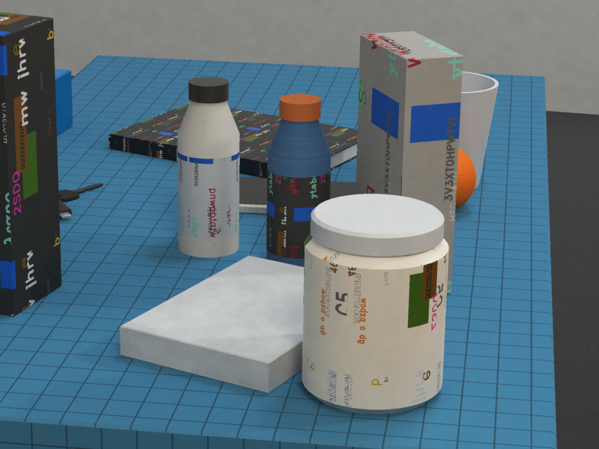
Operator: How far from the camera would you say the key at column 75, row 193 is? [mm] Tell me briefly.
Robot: The camera is 1382 millimetres from the key at column 75, row 193.
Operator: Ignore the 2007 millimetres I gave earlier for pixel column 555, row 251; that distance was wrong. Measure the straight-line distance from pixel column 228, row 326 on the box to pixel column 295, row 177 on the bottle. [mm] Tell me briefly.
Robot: They're about 164 millimetres apart.
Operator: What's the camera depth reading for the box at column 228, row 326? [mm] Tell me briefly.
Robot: It's 1063 millimetres away.
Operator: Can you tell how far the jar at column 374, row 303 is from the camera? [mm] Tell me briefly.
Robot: The depth is 962 millimetres.
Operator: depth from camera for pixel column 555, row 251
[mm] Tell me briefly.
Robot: Roughly 3186 millimetres from the viewpoint.
